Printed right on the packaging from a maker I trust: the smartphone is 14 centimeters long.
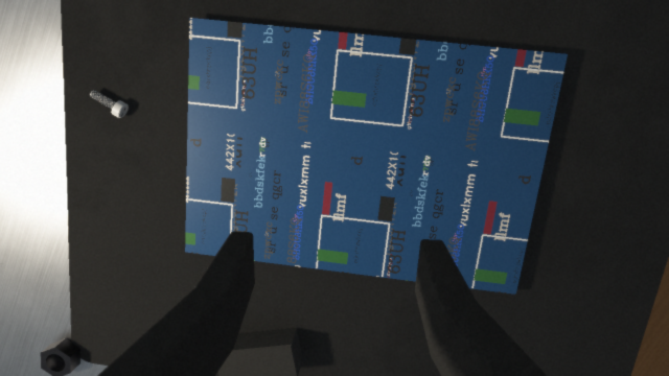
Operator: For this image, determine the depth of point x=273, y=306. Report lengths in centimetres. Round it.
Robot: 37 centimeters.
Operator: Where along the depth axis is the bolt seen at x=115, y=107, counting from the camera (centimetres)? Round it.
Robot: 33 centimeters.
